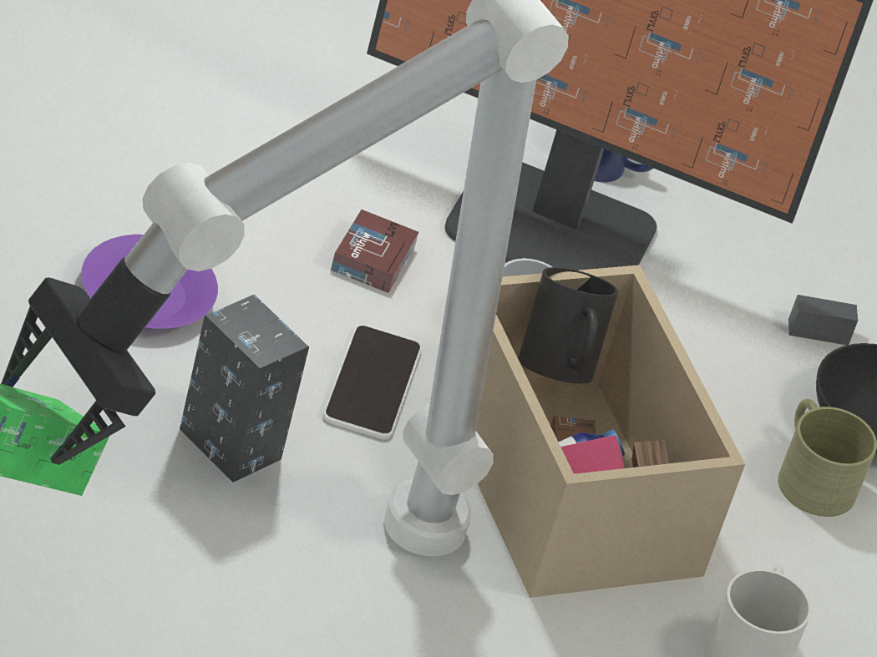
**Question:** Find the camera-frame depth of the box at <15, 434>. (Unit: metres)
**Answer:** The box at <15, 434> sits 3.24 m from the camera.

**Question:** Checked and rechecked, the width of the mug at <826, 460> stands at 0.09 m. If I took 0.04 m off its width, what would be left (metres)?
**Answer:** It works out to 0.05 m.

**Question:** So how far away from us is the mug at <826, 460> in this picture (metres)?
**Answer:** Relative to the camera, the mug at <826, 460> sits at a depth of 3.96 m.

